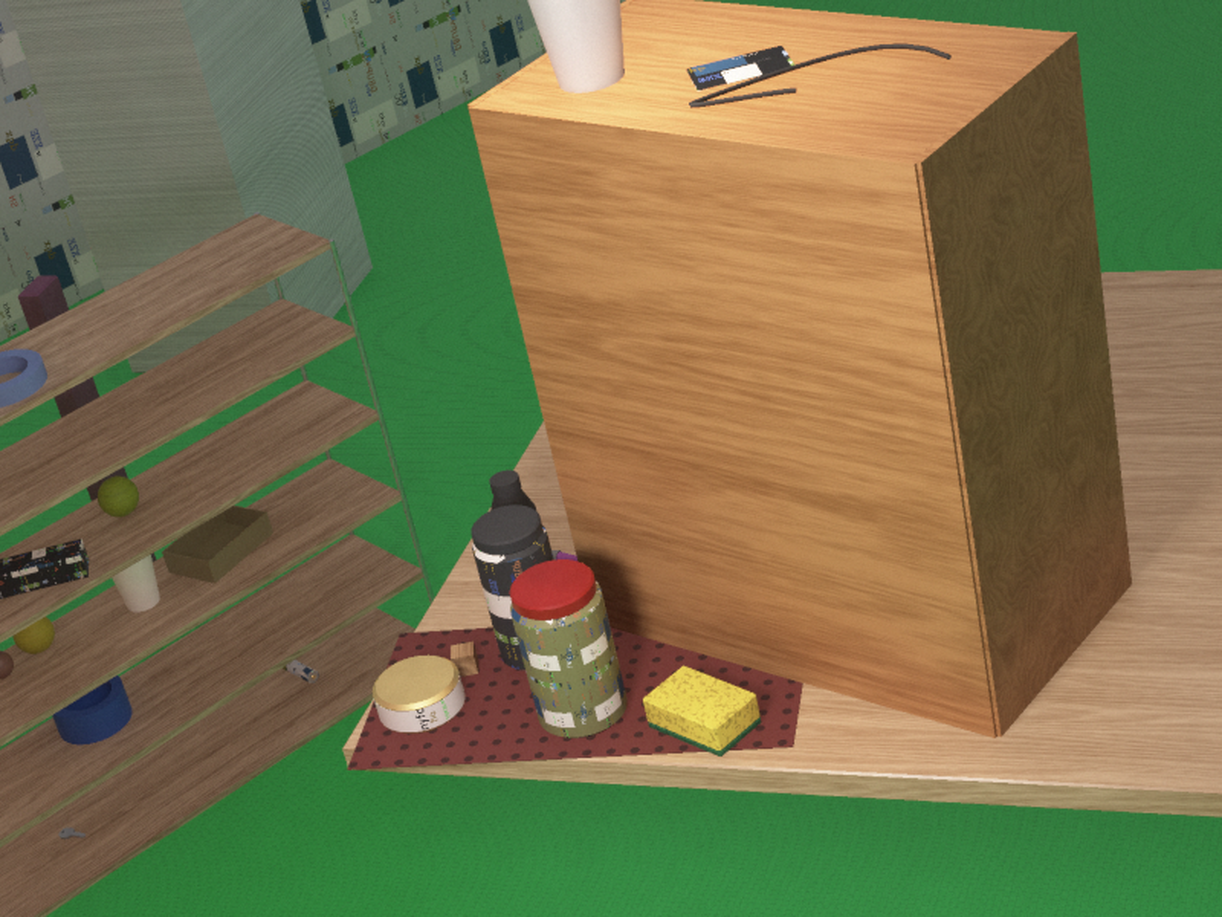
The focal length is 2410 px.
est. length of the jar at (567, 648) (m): 0.16
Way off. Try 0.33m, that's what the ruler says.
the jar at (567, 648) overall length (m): 0.33
